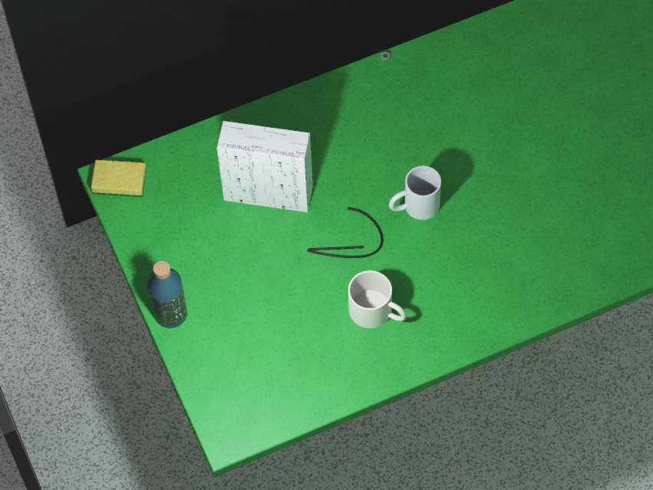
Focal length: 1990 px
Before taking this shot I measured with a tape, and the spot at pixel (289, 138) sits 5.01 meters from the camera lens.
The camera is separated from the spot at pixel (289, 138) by 5.01 meters.
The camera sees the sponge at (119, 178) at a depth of 5.24 meters.
